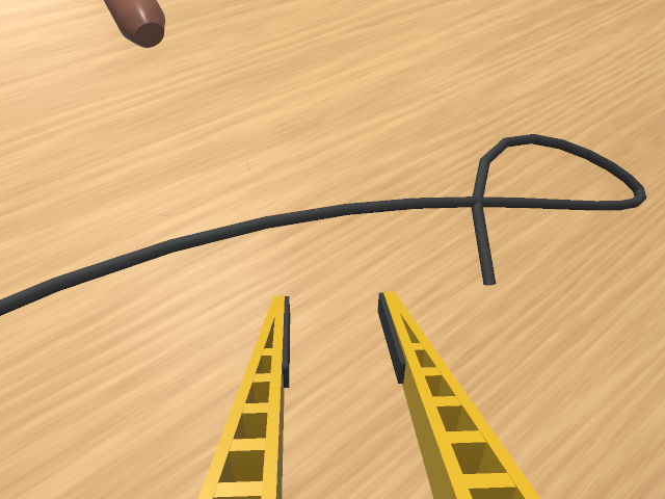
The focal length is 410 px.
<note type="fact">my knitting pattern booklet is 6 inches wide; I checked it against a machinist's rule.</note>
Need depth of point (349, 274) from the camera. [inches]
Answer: 6.9
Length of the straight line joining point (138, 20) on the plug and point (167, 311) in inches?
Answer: 4.8
